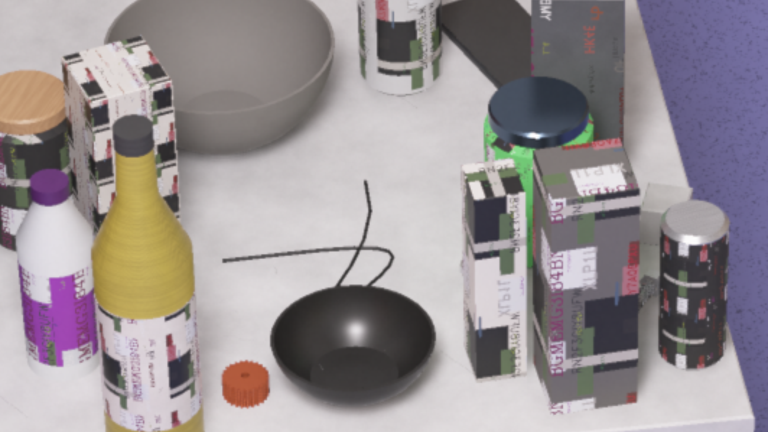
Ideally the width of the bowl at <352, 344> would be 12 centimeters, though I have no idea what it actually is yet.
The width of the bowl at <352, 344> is 13 centimeters.
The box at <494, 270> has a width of 5 centimeters.
